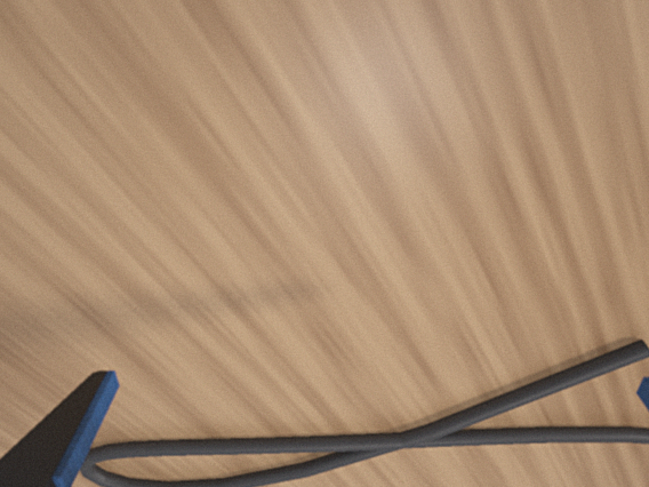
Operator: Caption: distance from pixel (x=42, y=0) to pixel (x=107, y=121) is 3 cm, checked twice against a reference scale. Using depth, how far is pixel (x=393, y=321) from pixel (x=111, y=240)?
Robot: Approximately 10 cm.
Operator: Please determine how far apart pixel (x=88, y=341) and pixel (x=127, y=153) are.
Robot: Approximately 8 cm.
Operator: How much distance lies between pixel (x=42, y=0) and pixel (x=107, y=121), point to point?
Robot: 3 cm.
